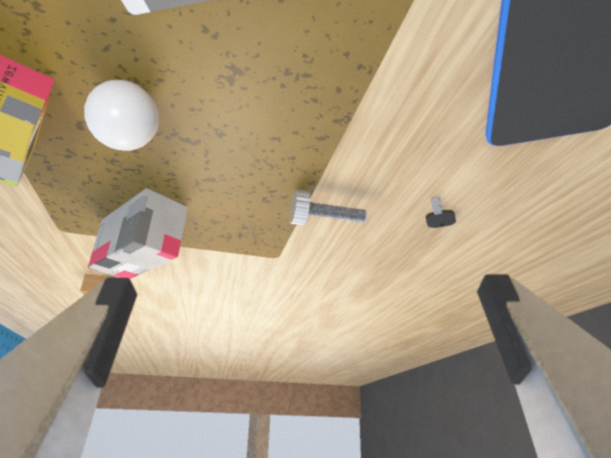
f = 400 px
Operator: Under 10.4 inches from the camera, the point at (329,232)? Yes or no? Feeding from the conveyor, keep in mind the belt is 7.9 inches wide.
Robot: No.
